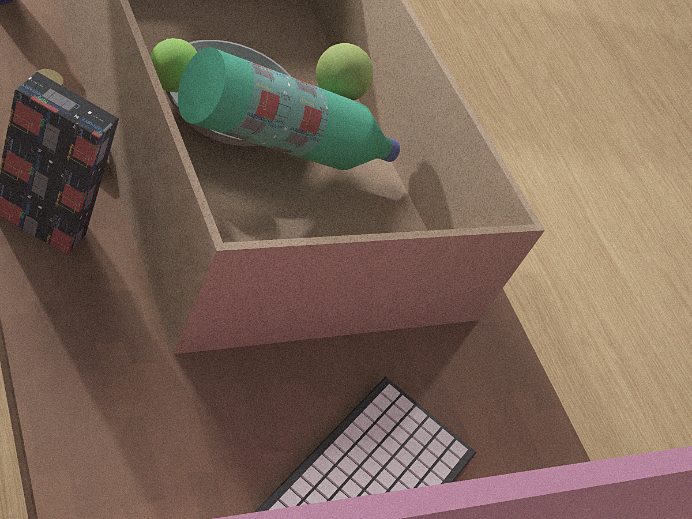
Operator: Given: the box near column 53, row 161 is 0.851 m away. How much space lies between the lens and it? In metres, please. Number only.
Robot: 0.851
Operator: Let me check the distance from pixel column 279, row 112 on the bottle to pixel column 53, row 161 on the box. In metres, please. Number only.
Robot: 0.211
